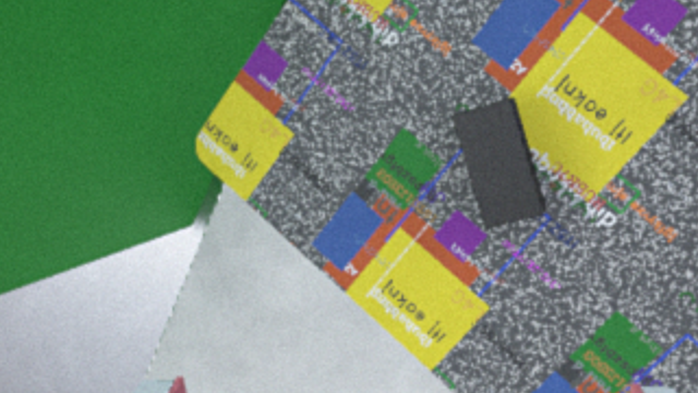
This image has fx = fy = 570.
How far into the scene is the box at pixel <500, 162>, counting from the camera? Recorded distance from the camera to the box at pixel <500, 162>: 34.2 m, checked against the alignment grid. That 34.2 m doesn't fit this picture. I'd estimate 34.2 cm.
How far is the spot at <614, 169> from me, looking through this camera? 35.4 cm
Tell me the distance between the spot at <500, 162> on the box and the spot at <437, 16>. 11.2 cm
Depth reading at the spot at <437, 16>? 37.8 cm
